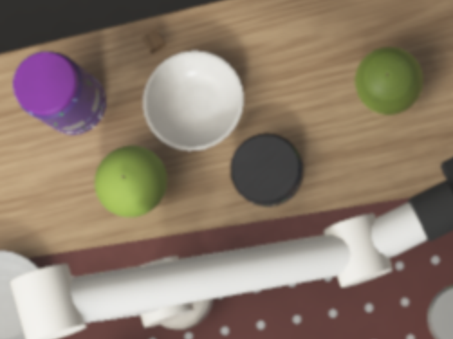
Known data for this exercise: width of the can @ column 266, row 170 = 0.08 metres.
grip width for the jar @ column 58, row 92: 0.07 metres
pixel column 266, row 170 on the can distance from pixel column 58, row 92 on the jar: 0.25 metres
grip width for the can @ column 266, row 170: 0.08 metres
